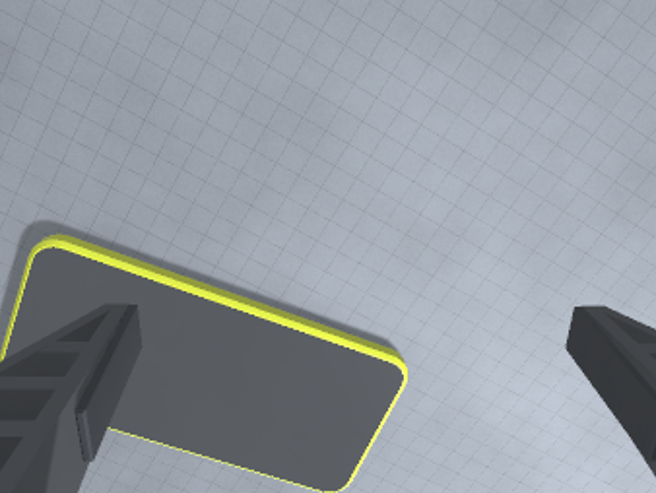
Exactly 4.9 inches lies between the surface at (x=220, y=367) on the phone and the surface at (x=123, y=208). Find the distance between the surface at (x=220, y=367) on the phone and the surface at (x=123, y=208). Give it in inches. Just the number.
4.9

